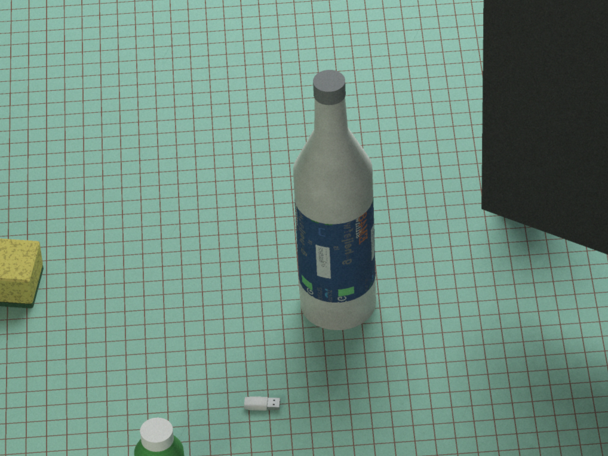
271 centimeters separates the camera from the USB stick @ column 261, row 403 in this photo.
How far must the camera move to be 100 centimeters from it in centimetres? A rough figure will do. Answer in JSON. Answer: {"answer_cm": 171}
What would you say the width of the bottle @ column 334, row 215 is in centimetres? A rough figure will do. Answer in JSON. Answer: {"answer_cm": 7}
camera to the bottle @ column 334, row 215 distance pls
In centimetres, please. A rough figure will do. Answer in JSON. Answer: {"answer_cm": 267}
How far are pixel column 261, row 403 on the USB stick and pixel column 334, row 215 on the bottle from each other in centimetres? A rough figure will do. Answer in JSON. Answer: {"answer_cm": 19}
